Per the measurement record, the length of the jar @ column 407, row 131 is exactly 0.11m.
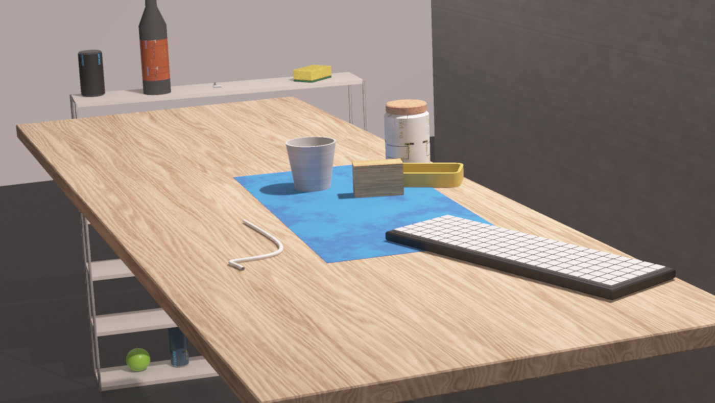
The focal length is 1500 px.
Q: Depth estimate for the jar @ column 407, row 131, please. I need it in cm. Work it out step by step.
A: Real span = 11.0 cm (as stated)
Opposite edges: (406, 99), (407, 162)
Span in the image = √((407 − 406)² + (162 − 99)²) = 63 px
Distance = focal length × real span / span in the image = 1500 × 11.0 / 63 = 261.9 cm
